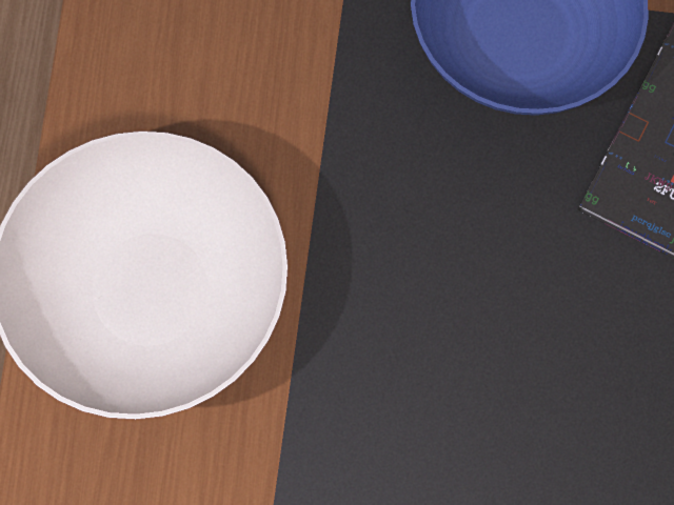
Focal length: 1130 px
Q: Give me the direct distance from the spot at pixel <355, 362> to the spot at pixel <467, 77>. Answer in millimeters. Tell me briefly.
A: Around 221 millimetres.
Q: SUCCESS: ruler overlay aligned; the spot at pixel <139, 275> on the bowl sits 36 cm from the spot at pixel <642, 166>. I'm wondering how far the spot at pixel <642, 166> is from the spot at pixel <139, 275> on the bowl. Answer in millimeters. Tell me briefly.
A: Based on your figure, 360 millimetres.
